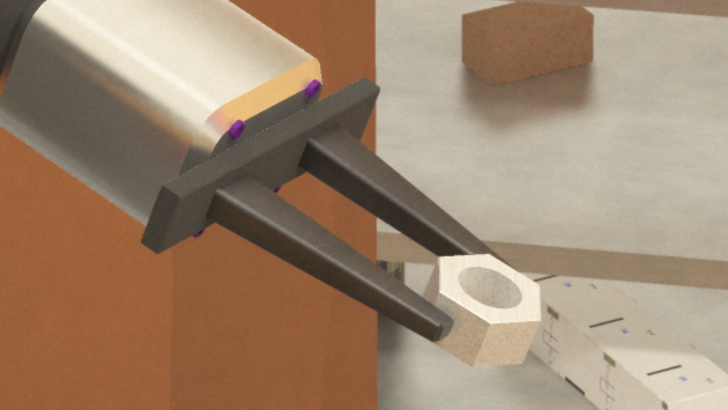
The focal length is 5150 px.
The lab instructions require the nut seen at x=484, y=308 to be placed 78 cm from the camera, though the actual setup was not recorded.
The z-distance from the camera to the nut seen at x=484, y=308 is 122 cm.
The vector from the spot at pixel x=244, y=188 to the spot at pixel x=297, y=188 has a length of 50 cm.
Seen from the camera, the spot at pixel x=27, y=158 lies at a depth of 172 cm.
